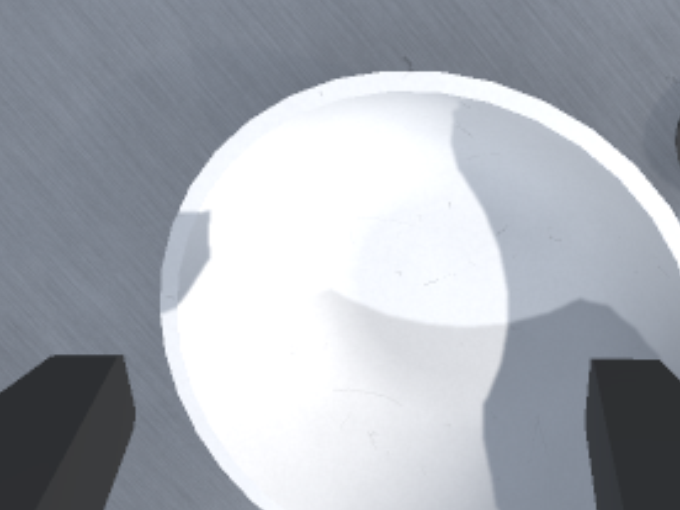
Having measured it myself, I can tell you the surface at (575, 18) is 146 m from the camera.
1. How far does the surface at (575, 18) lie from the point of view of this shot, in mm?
I think there's been a mix-up: it looks like 146 mm, not 146 m.
